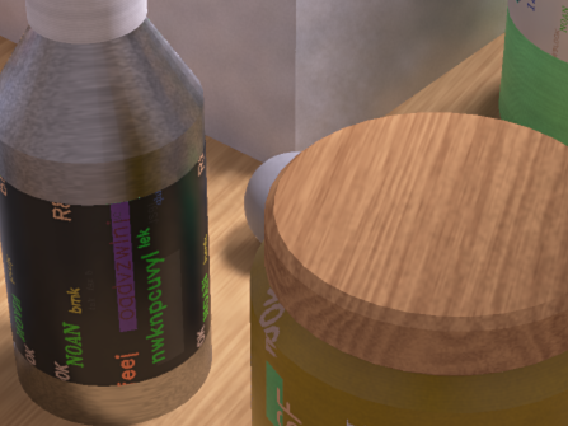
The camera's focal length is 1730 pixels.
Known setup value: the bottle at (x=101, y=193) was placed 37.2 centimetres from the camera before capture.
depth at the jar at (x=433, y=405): 29.3 centimetres
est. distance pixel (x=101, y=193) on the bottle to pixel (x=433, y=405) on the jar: 10.8 centimetres
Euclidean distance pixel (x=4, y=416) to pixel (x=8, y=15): 17.7 centimetres
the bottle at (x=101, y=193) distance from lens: 37.2 centimetres
